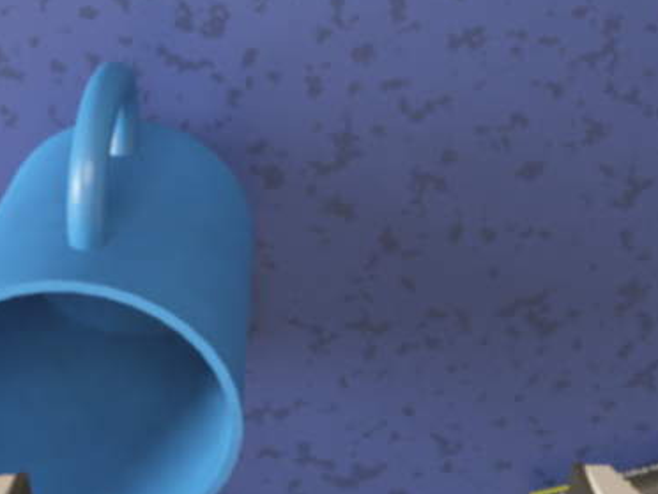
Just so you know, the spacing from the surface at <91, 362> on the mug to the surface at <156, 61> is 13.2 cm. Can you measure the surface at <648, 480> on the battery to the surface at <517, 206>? 16.5 cm
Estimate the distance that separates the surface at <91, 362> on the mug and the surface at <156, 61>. 13.2 cm
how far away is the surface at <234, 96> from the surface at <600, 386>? 22.7 cm
